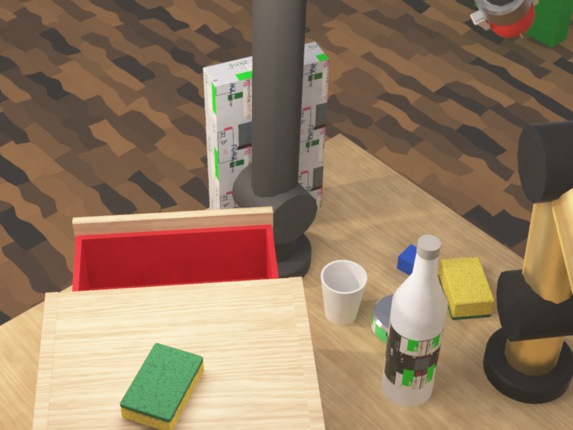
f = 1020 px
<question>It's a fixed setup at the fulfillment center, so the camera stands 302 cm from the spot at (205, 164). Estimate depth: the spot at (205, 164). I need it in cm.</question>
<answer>302 cm</answer>
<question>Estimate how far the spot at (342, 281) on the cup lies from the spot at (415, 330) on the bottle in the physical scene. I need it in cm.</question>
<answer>About 25.1 cm</answer>
